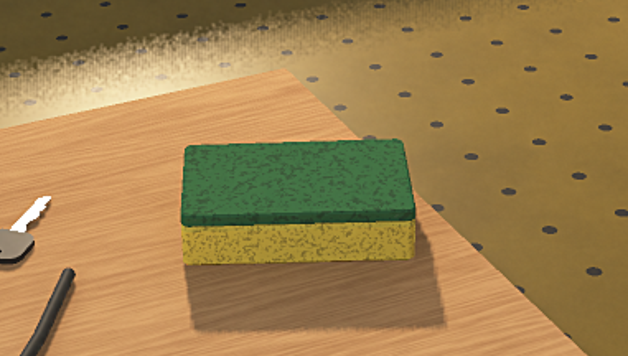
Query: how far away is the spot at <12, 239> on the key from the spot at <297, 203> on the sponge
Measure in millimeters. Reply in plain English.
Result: Straight-line distance, the spot at <297, 203> on the sponge to the spot at <12, 239> on the key: 133 mm.
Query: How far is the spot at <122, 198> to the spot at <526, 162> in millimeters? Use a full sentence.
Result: From the spot at <122, 198> to the spot at <526, 162> it is 198 mm.
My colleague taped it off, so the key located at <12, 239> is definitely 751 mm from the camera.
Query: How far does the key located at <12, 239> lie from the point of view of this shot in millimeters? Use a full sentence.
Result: The distance from the camera to the key located at <12, 239> is 751 mm.
